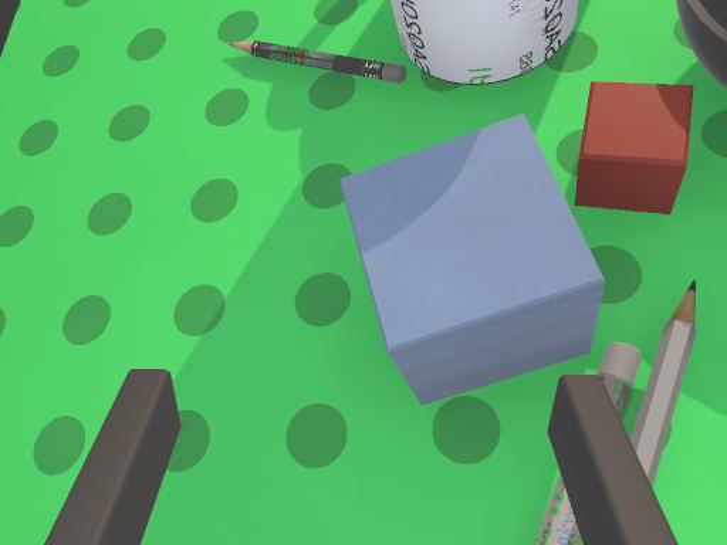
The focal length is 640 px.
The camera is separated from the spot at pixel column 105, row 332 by 25.5 cm.
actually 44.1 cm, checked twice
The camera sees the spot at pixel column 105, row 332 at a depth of 44.1 cm.
